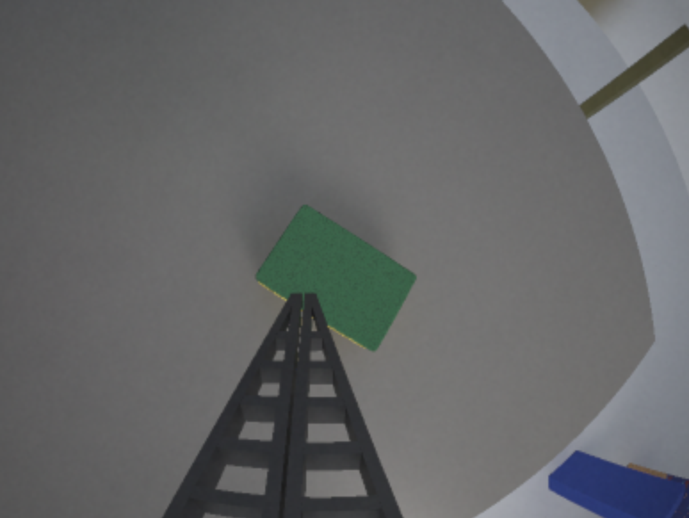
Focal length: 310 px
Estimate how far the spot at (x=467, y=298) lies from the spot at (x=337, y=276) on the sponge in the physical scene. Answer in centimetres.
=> A string stretched from the spot at (x=337, y=276) on the sponge to the spot at (x=467, y=298) would measure 12.6 centimetres.
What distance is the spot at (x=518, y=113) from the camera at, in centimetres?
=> Seen from the camera, the spot at (x=518, y=113) lies at a depth of 31.6 centimetres.
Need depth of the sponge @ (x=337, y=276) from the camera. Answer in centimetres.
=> The sponge @ (x=337, y=276) sits 20.6 centimetres from the camera.
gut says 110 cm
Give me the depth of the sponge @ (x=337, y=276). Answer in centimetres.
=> The sponge @ (x=337, y=276) sits 20.6 centimetres from the camera.
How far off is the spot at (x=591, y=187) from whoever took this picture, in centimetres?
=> Relative to the camera, the spot at (x=591, y=187) sits at a depth of 32.6 centimetres.
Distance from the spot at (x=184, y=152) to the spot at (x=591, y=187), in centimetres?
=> Taking depth into account, the spot at (x=591, y=187) and the spot at (x=184, y=152) are 48.5 centimetres apart.
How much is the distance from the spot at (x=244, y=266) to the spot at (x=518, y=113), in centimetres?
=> A straight line from the spot at (x=244, y=266) to the spot at (x=518, y=113) would be 35.7 centimetres long.
